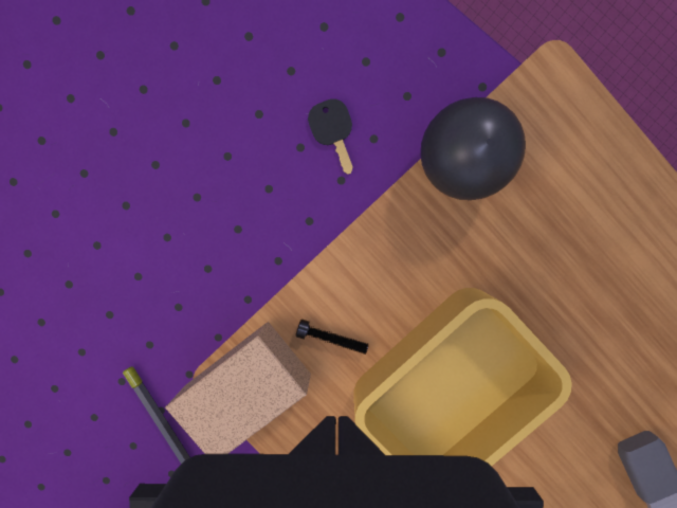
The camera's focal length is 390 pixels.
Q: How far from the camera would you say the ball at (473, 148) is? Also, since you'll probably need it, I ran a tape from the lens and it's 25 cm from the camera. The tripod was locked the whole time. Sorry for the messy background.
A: 25 cm
